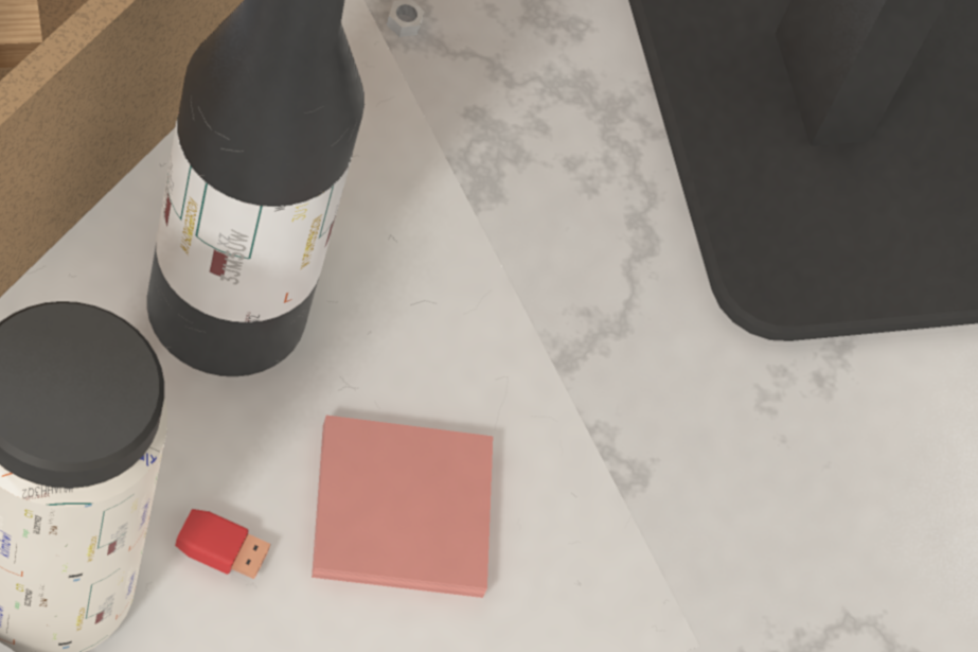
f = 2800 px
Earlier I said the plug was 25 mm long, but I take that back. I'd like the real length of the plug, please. About 30 mm.
